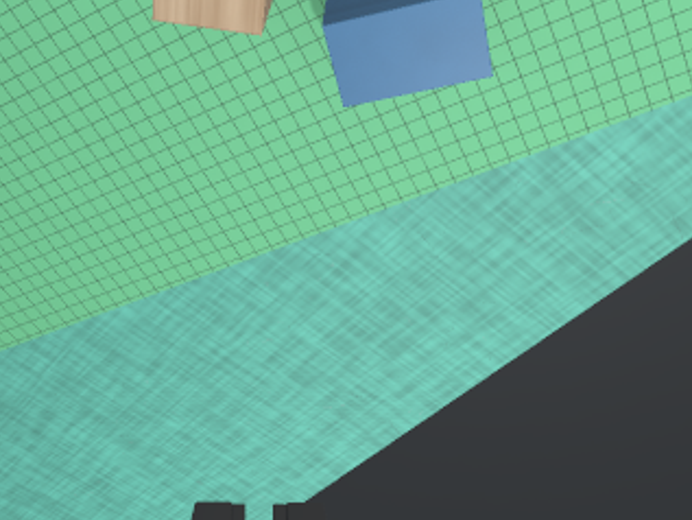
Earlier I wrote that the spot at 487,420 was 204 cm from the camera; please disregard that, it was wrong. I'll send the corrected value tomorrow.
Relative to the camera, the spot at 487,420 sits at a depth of 147 cm.
